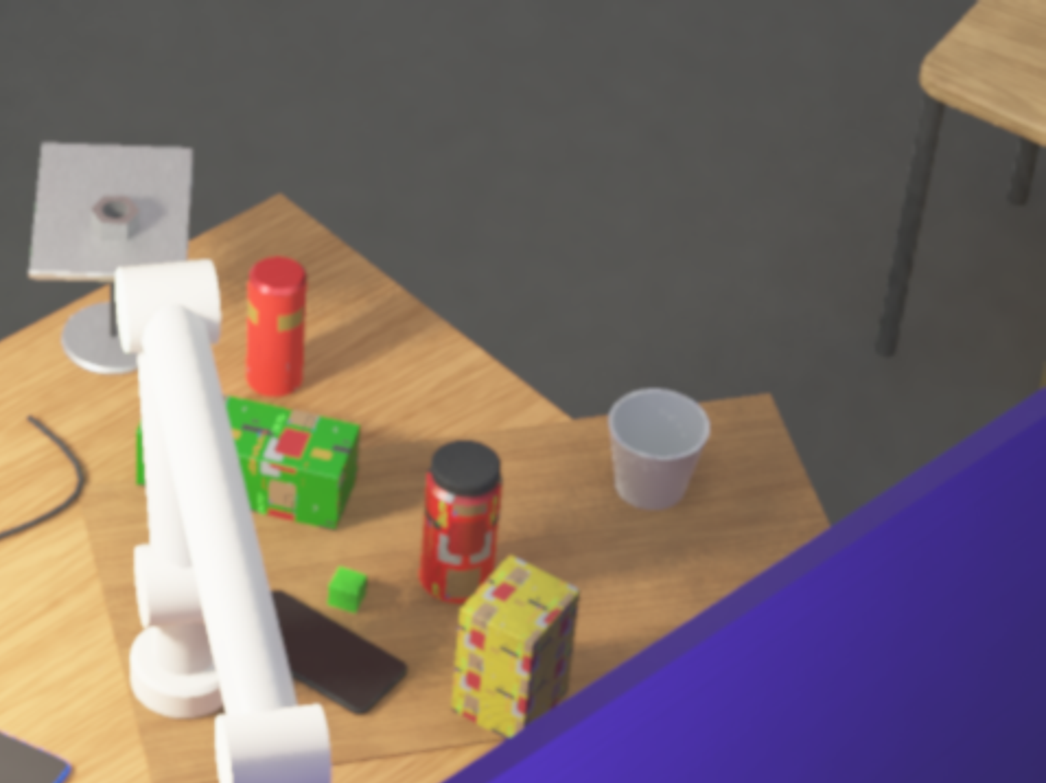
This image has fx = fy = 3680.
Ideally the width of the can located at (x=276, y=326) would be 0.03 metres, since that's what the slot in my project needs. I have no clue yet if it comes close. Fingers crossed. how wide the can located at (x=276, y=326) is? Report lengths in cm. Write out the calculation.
Depth ≈ 335.5 cm
Edge pixels: (249, 325), (304, 328)
Size in pixels = √((304 - 249)² + (328 - 325)²) = 55 px
Real size = depth × size in pixels / focal length = 335.5 × 55 / 3680 = 5.0 cm
